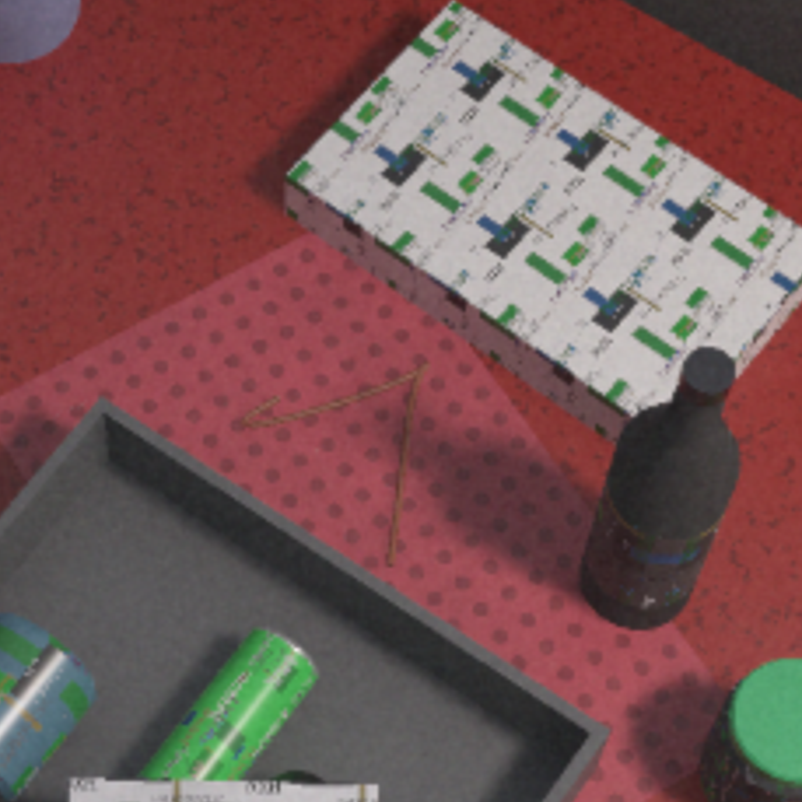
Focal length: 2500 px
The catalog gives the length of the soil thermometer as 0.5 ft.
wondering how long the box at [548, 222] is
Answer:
1.1 ft
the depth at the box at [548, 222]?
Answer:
5.7 ft
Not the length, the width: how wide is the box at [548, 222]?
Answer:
0.7 ft
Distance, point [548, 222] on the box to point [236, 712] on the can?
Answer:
1.4 ft
